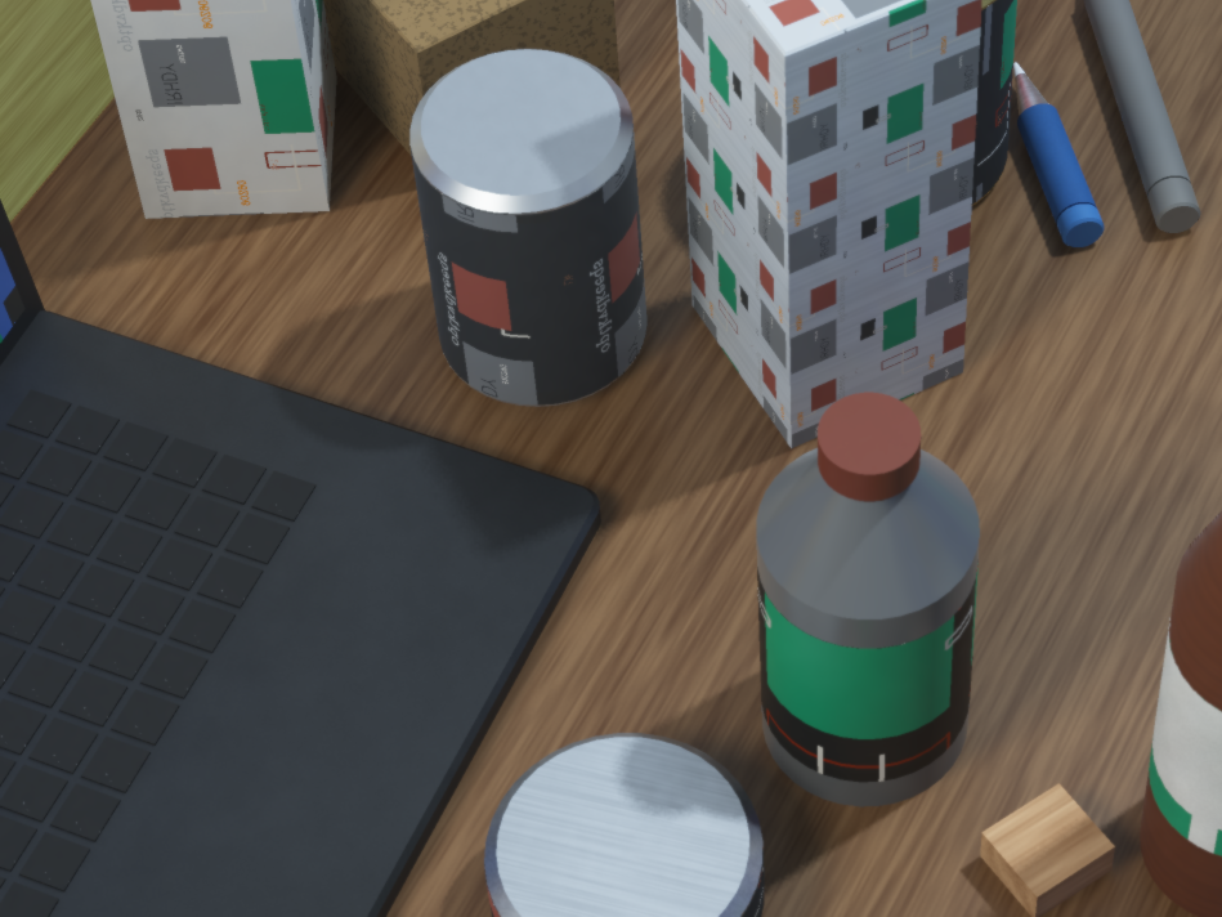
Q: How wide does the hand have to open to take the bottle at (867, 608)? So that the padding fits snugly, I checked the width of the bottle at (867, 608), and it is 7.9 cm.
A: 7.9 cm.
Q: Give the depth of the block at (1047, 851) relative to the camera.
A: 122.1 cm.
